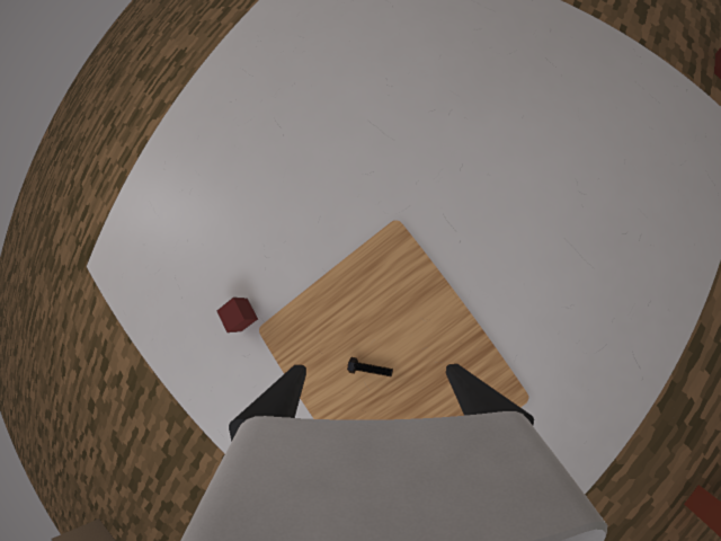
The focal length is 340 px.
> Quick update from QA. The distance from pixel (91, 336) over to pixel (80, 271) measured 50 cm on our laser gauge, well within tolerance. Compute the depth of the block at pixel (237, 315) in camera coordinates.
44.5 cm
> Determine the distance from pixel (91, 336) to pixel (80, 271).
50 cm
